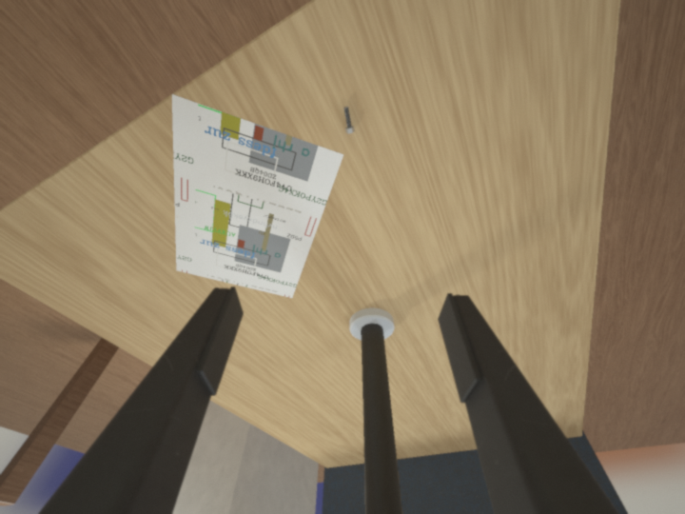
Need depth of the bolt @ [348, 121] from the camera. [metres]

0.35 m

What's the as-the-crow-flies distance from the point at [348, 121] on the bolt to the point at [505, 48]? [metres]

0.177 m

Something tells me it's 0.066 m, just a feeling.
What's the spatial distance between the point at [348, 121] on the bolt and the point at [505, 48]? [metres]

0.177 m

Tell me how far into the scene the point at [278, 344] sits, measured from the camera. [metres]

0.67 m

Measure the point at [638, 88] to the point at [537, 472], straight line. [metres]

1.459 m

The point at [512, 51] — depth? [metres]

0.309 m

